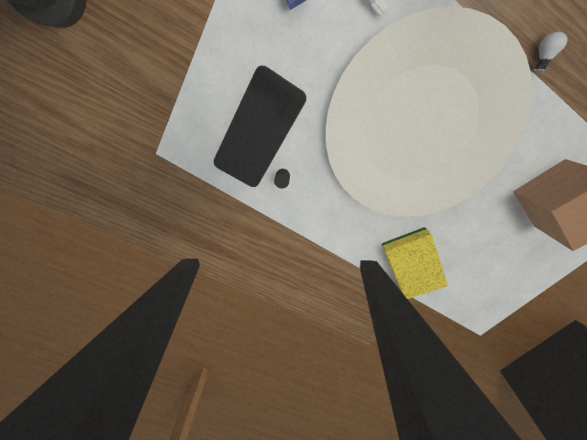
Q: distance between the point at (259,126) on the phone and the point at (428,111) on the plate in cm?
Straight line: 22.3 cm.
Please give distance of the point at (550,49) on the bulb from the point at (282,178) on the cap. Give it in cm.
Approximately 34.1 cm.
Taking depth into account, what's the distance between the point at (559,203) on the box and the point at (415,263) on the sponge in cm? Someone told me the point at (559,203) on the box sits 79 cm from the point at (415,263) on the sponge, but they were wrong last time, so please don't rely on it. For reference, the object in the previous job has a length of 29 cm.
Roughly 19.1 cm.
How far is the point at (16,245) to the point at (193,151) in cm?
About 176 cm apart.
